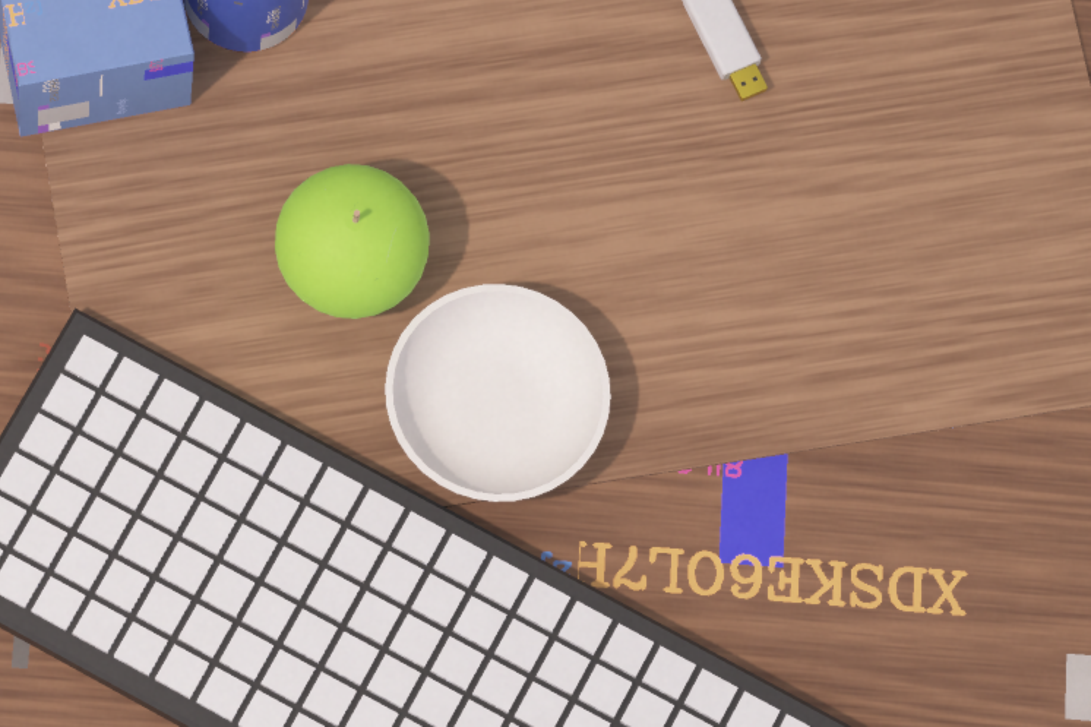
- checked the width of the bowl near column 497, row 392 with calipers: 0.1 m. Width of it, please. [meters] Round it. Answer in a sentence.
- The span of the bowl near column 497, row 392 from edge to edge is 0.1 m.
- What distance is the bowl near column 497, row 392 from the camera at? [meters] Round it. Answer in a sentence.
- In camera coordinates, the bowl near column 497, row 392 has a depth of 2.4 m.
